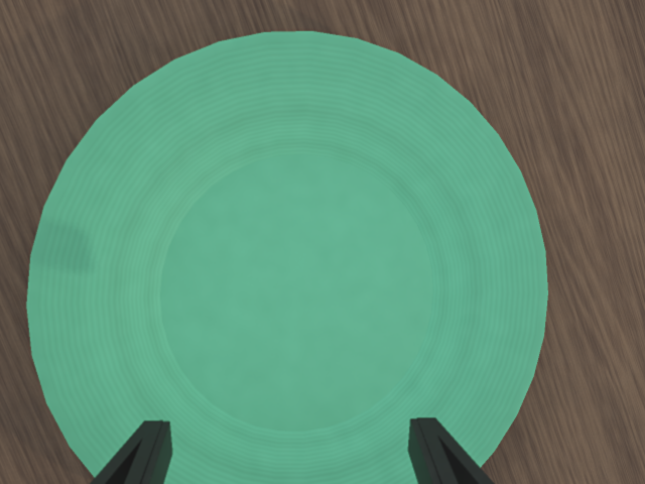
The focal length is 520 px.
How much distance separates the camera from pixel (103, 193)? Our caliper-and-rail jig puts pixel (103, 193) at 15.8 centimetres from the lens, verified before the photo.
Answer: 15.8 centimetres
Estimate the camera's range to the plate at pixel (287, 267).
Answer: 18.2 centimetres
